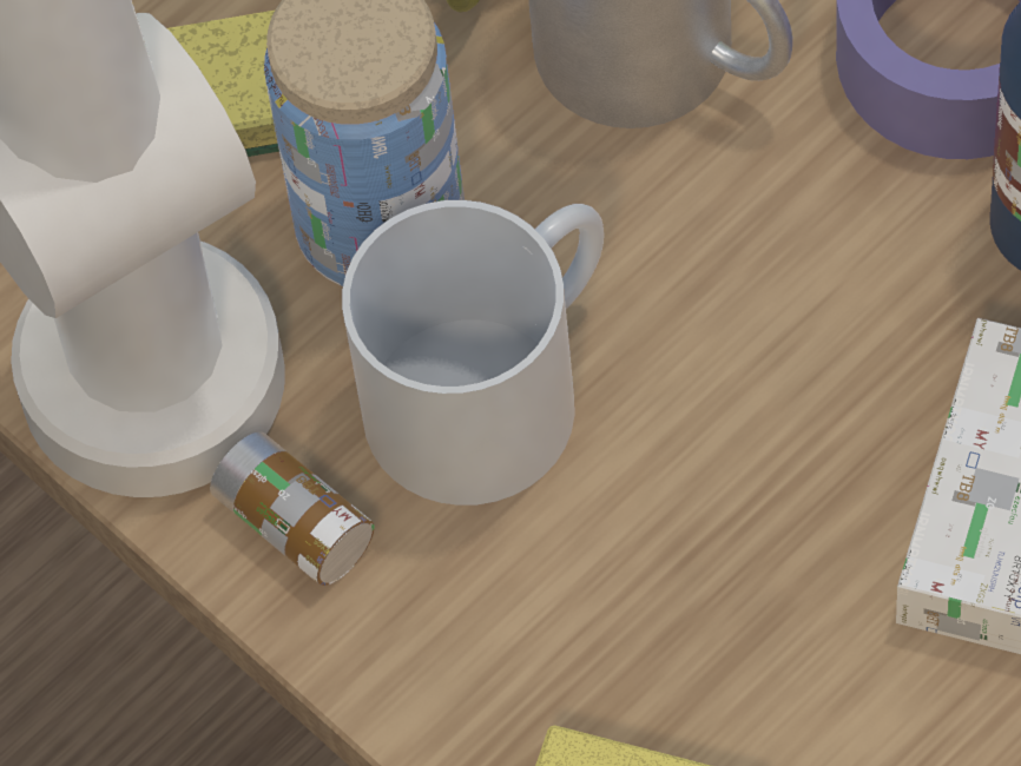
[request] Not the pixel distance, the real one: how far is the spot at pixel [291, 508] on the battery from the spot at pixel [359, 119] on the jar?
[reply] ~0.5 feet
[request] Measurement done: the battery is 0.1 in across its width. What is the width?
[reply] About 0.1 feet, going by the photo. Is 0.1 in a typo?
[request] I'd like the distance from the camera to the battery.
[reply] ~6.2 feet
